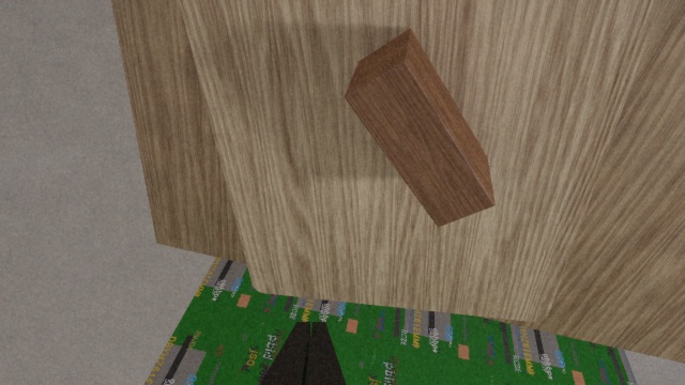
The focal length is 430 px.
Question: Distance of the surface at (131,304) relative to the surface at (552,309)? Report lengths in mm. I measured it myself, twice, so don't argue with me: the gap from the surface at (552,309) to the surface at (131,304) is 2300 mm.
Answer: 2300 mm

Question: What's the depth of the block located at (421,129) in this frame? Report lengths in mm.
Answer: about 336 mm

